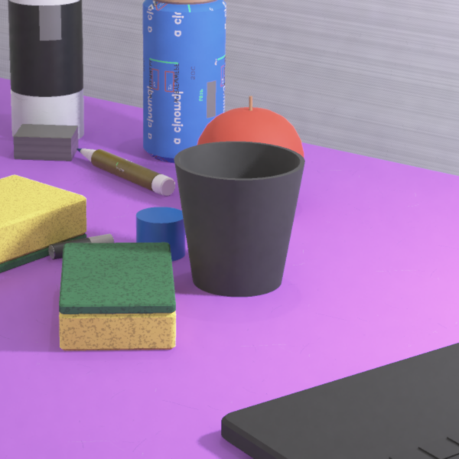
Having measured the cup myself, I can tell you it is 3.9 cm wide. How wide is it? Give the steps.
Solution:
Actual span = 3.9 cm (given)
There's nothing to calculate: the width is 3.9 cm.
